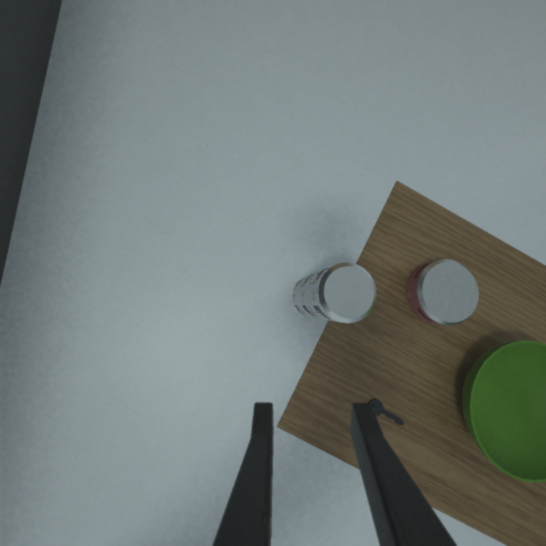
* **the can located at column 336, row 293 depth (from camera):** 0.24 metres
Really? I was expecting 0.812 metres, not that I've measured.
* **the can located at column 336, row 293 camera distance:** 0.24 metres
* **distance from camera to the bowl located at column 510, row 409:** 0.382 metres
